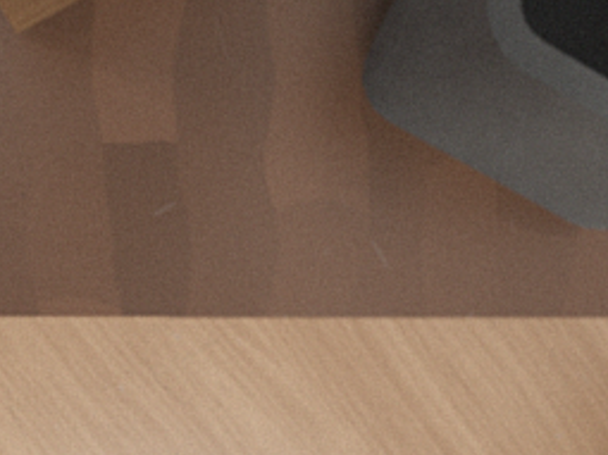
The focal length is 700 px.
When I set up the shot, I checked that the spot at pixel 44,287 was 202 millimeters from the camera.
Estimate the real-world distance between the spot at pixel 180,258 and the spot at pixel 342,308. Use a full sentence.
A string stretched from the spot at pixel 180,258 to the spot at pixel 342,308 would measure 53 millimeters.
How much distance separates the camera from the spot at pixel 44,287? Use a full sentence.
The spot at pixel 44,287 is at a depth of 202 millimeters.
